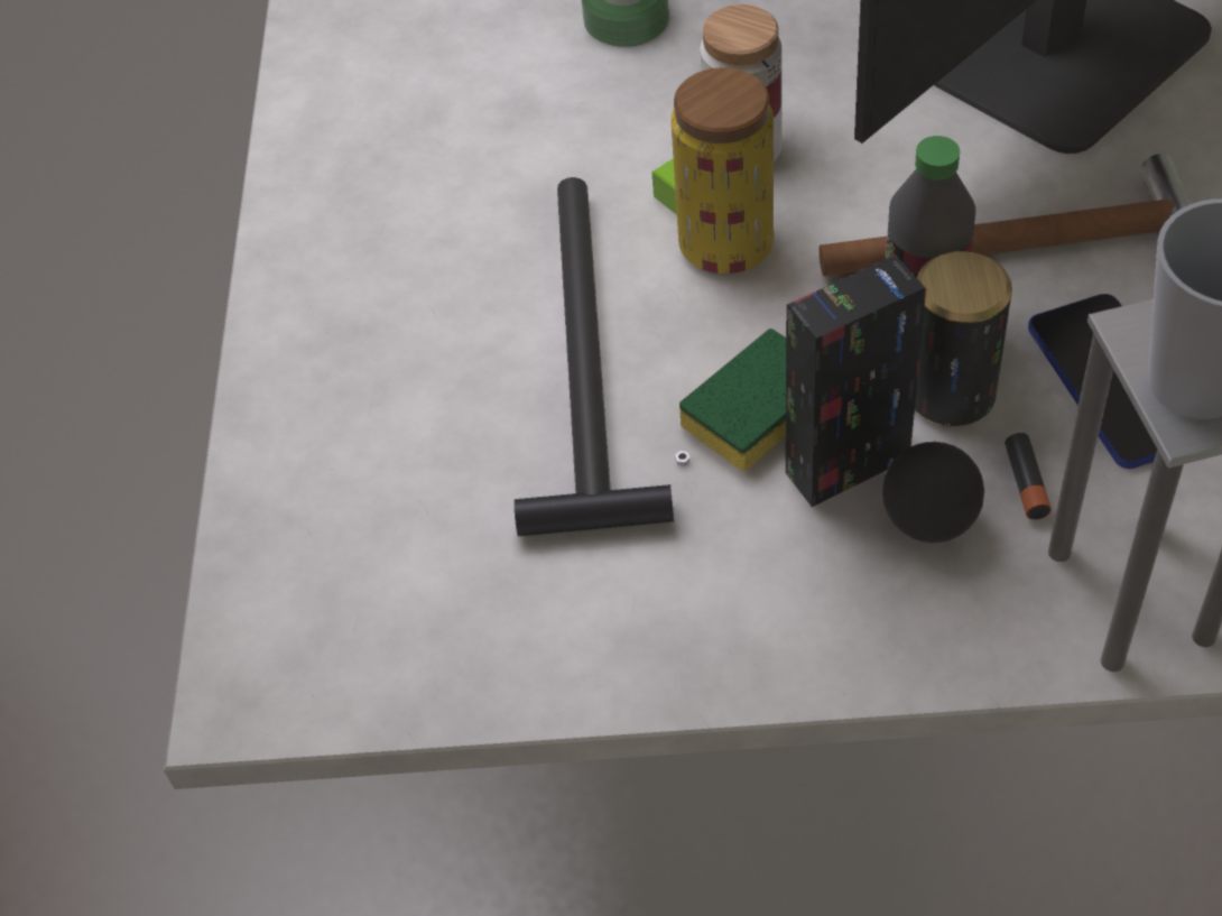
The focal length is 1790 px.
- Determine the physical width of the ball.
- 6.8 centimeters
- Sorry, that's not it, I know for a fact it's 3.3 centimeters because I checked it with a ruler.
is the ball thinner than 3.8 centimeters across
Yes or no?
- Yes
